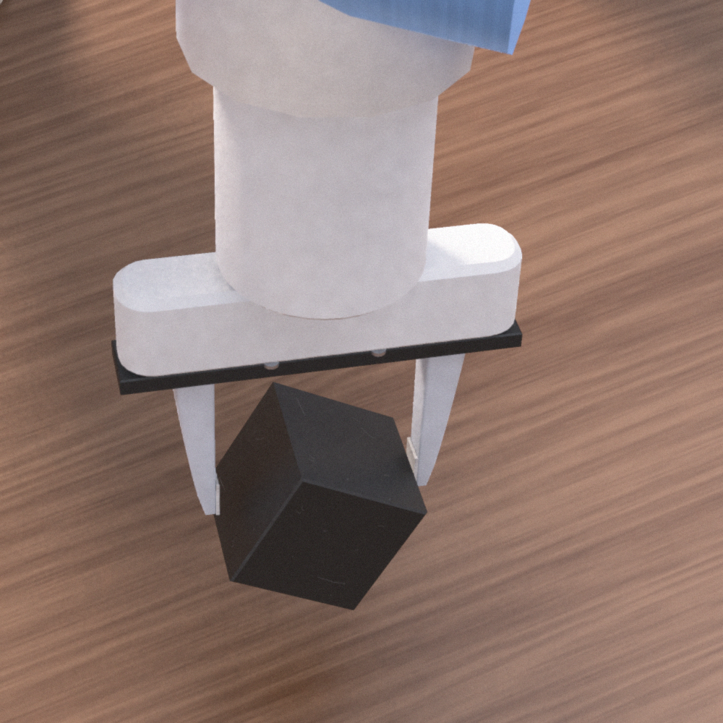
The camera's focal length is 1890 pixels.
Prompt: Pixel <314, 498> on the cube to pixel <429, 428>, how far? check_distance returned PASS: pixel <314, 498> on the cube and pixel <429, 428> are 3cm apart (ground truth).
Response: 3cm

